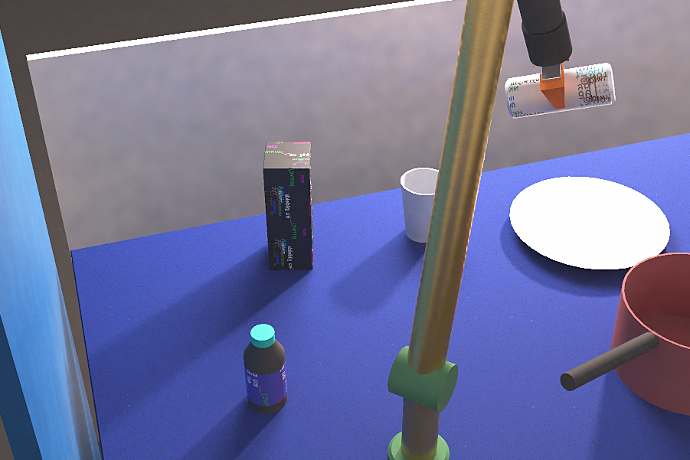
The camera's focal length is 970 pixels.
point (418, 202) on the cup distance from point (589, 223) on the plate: 0.3 meters
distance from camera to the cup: 1.49 meters
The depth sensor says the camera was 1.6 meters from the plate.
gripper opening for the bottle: 0.05 meters
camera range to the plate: 1.6 meters
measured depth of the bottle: 1.23 meters
